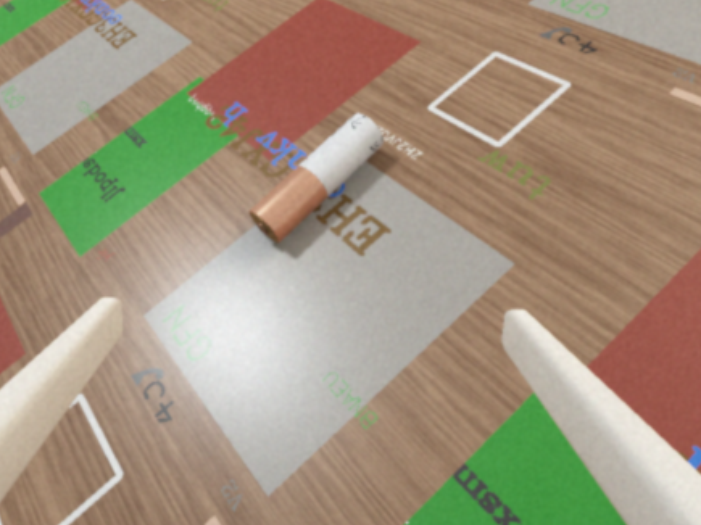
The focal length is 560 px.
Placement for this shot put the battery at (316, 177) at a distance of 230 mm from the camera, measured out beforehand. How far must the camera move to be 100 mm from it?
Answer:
130 mm
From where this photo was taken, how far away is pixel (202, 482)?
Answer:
around 191 mm
